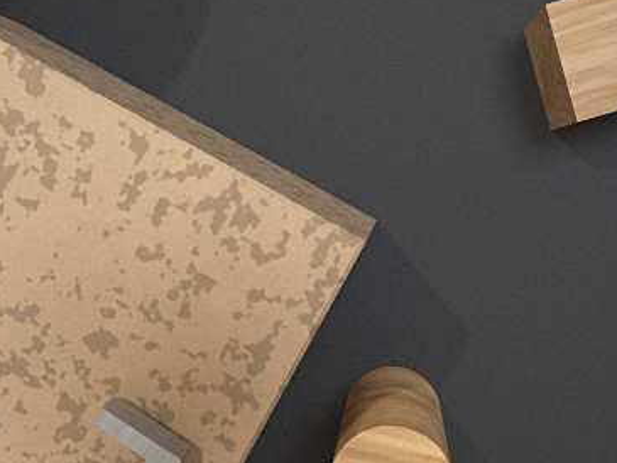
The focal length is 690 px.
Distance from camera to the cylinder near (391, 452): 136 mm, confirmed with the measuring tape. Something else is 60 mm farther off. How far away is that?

196 mm

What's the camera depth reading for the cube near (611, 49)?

roughly 142 mm

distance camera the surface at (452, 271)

roughly 174 mm

